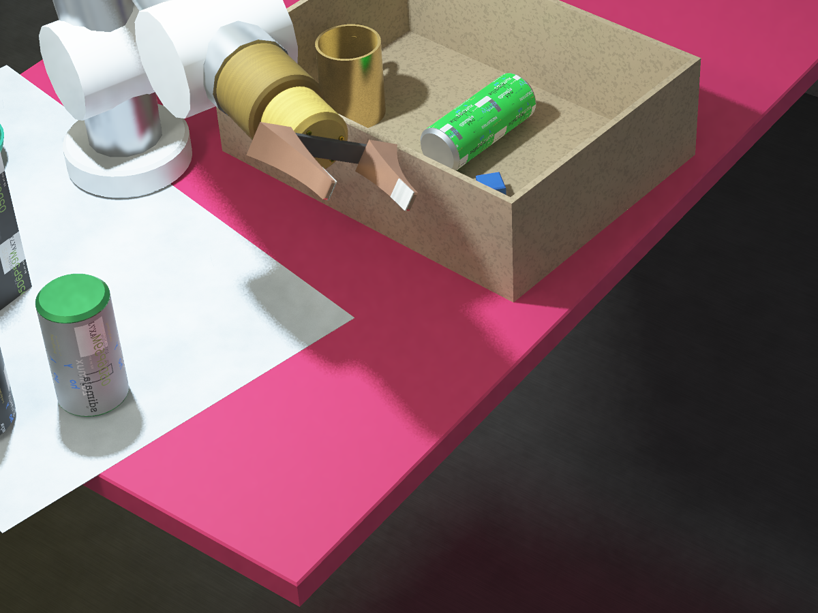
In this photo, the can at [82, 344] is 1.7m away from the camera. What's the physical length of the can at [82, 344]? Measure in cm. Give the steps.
Depth = 170.0 cm (your figure)
Endpoints: (67, 274), (96, 416)
Apparent span = √((96 - 67)² + (416 - 274)²) = 145 px
Focal length ≈ 1910 px
Actual span = depth · apparent span / focal length = 170.0 · 145 / 1910 = 12.9 cm
